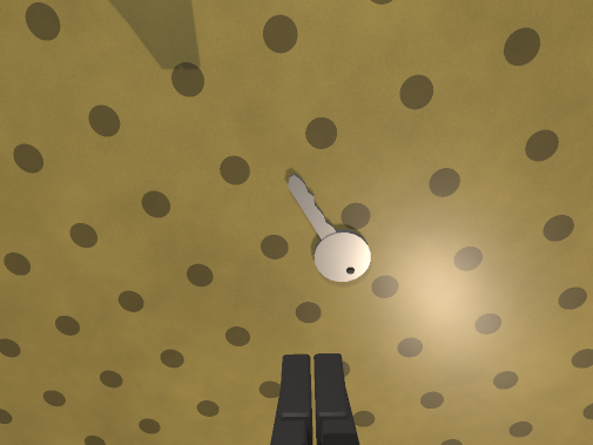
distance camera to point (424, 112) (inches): 6.3
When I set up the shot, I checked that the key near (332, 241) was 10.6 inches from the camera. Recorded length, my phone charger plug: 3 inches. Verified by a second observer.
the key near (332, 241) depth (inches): 10.6
